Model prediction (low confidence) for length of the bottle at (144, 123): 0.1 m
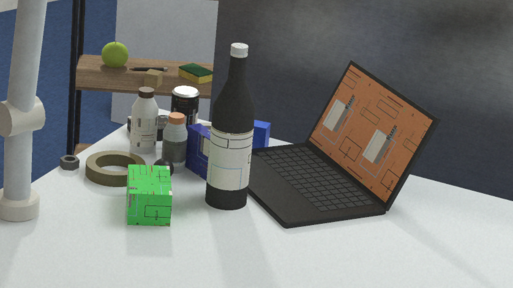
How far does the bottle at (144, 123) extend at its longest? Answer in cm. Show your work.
Depth ~ 258.4 cm
Endpoints: (142, 154), (146, 87)
Span in the image = sqrt((146 - 142)**2 + (154 - 87)**2) = 67 px
Focal length ~ 1340 px
Actual span = depth * span in the image / focal length = 258.4 * 67 / 1340 = 12.9 cm
